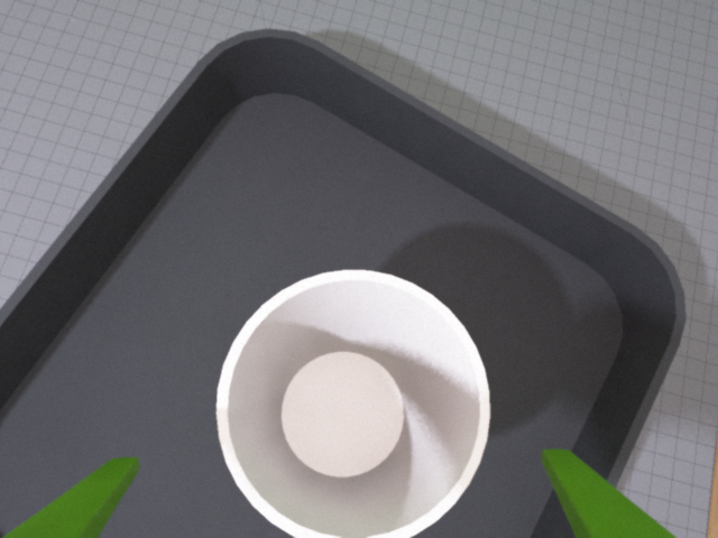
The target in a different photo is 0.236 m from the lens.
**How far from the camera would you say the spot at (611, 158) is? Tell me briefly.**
It's roughly 0.322 m from the lens.

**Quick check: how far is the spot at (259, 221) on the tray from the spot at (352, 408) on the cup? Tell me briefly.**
Close to 0.096 m.

